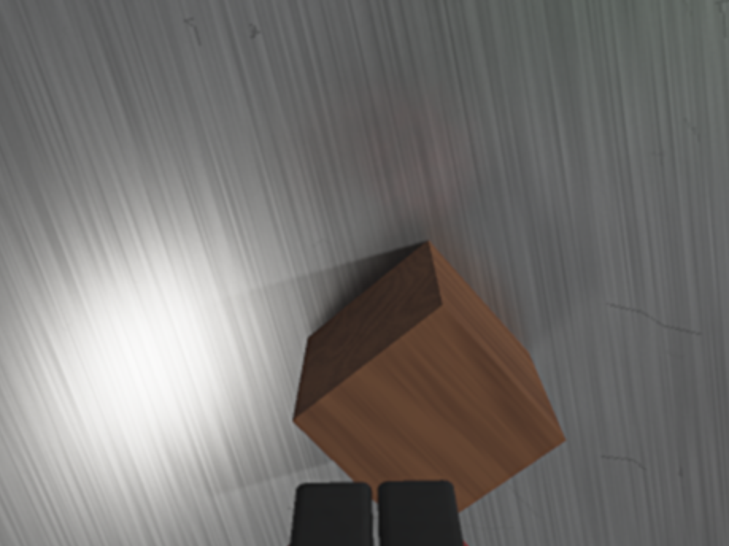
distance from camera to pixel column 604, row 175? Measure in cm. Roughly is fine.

approximately 17cm

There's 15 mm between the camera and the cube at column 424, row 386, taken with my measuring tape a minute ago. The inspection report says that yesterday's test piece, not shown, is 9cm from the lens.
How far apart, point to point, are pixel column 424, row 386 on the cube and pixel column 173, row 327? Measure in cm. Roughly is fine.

approximately 7cm

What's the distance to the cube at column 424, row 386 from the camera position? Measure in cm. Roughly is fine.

About 15cm, going by the photo. Is 15 mm a typo?

